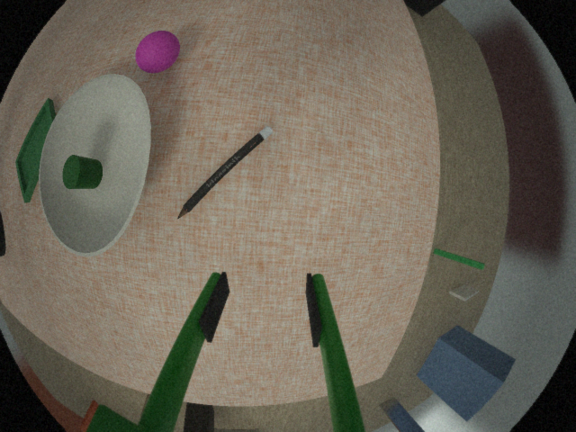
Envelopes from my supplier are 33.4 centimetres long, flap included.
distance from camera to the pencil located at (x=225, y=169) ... 13.1 centimetres
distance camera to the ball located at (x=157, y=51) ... 8.2 centimetres
